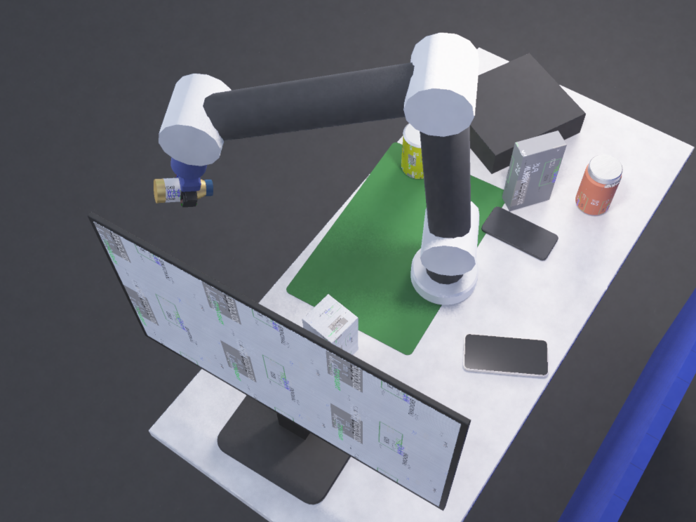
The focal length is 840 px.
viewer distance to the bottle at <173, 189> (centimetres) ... 149.5
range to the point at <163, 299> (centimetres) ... 126.7
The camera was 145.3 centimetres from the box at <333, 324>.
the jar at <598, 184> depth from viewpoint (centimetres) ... 163.7
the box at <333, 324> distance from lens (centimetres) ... 145.3
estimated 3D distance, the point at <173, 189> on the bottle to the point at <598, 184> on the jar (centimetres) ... 81.4
